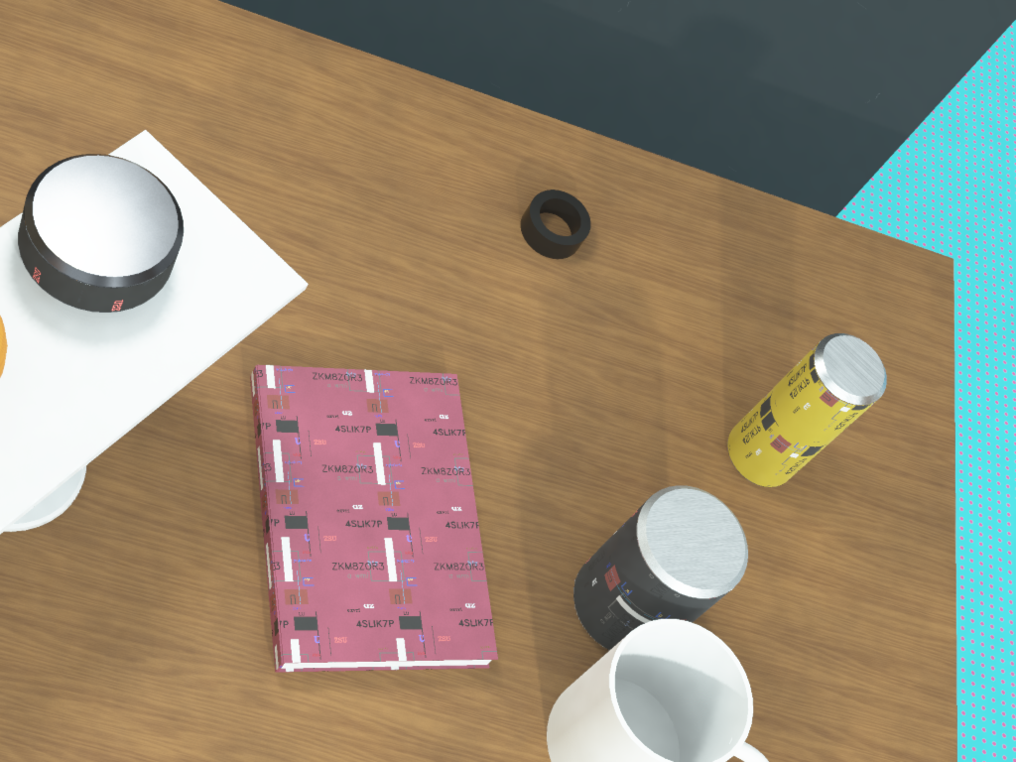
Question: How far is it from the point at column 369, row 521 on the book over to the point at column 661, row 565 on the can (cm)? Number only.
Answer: 18.6

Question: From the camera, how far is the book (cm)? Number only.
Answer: 111.1

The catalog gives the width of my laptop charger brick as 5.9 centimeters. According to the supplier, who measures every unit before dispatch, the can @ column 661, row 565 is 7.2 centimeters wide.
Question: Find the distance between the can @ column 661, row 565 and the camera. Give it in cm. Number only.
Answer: 106

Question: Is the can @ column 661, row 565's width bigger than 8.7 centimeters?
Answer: No

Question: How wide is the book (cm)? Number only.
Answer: 14

